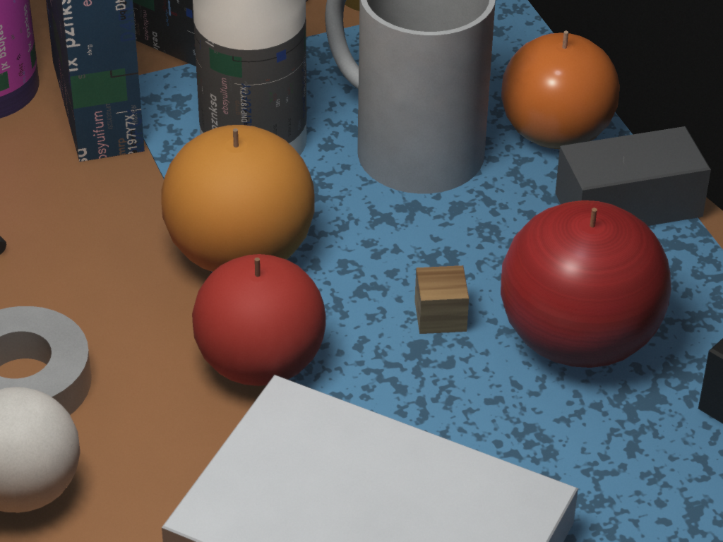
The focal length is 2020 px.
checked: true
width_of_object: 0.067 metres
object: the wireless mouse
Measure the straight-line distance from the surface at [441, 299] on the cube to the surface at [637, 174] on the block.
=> 0.134 metres
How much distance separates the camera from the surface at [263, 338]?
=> 0.947 metres
